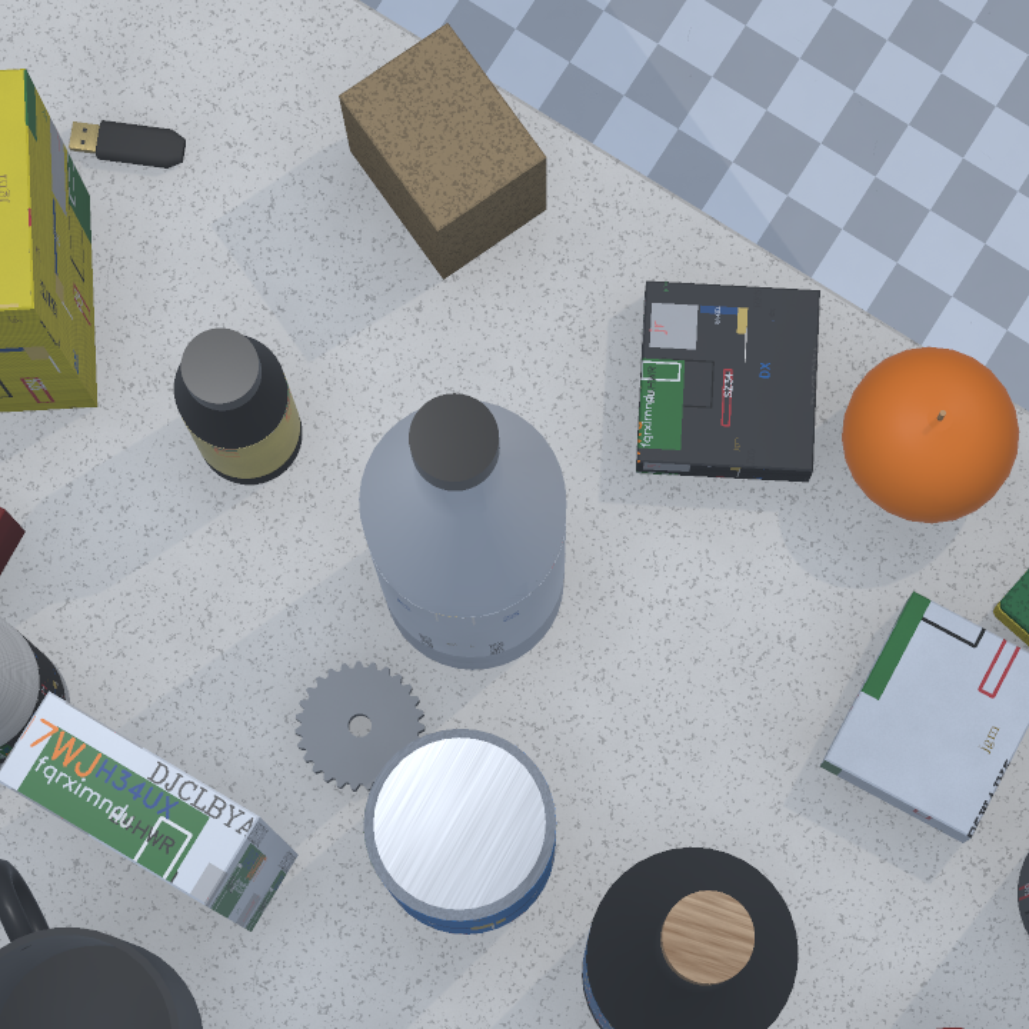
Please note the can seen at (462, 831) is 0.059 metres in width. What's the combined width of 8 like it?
0.472 metres
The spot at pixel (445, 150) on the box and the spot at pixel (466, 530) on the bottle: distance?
Around 0.192 metres
